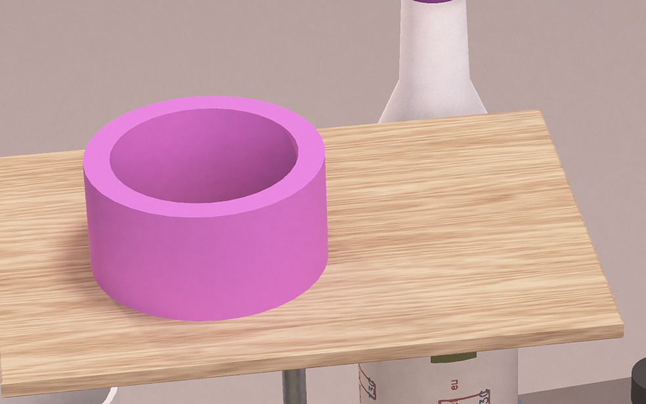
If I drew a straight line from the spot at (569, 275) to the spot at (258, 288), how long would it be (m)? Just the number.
0.13
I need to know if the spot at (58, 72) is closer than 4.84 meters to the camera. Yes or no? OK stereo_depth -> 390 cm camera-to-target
Yes.
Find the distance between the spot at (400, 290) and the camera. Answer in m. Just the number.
1.26
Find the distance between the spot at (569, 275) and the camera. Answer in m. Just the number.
1.27
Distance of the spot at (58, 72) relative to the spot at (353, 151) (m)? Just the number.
2.57
